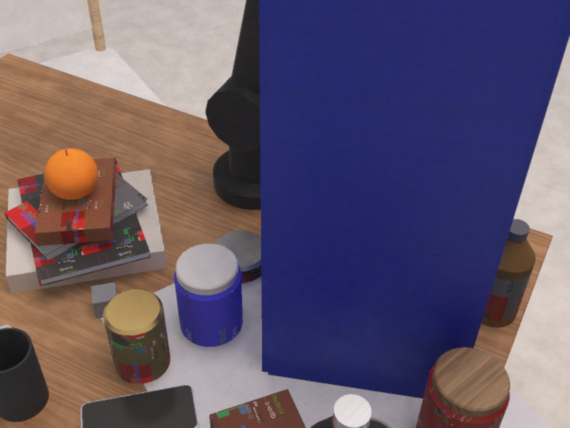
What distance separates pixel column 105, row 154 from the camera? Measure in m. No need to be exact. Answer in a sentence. The distance between the lens and pixel column 105, row 154 is 1.33 m.
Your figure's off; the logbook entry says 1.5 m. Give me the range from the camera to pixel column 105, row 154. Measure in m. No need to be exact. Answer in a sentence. The distance between the lens and pixel column 105, row 154 is 1.5 m.
